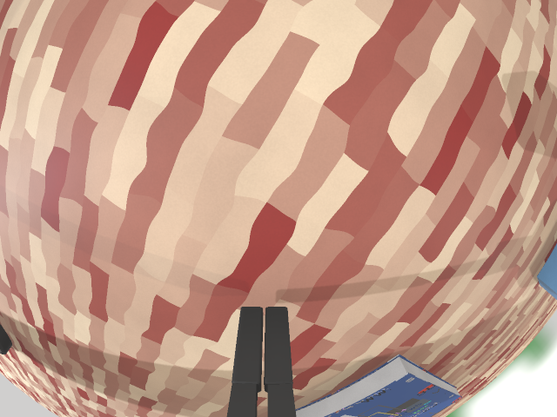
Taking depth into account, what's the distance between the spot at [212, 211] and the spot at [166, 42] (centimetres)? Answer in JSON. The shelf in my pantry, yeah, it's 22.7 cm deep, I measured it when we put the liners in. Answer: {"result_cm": 6.6}
